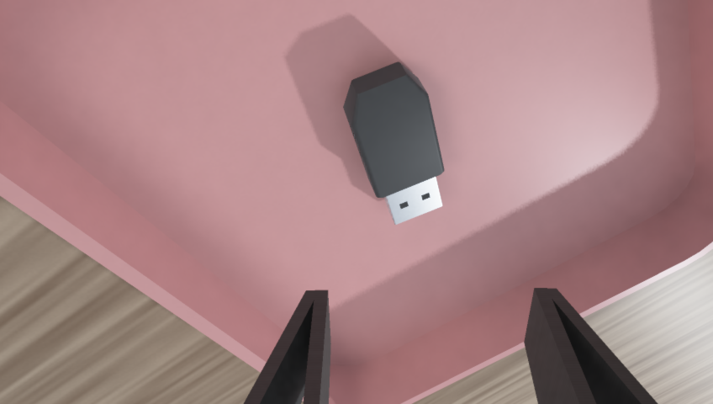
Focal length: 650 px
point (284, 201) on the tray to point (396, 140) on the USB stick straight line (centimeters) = 3
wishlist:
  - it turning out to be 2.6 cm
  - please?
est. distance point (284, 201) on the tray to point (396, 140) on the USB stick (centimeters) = 3
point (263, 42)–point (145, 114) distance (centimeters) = 2.5
